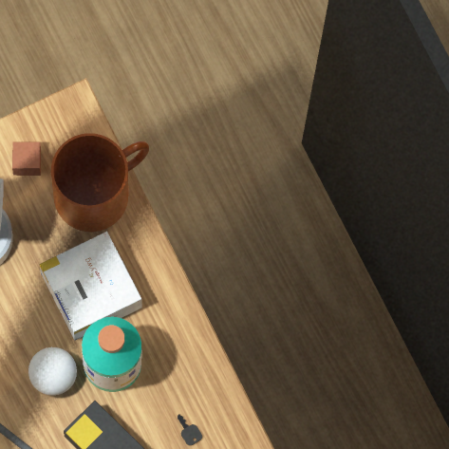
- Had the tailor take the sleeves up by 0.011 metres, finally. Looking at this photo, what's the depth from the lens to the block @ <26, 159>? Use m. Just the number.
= 3.68
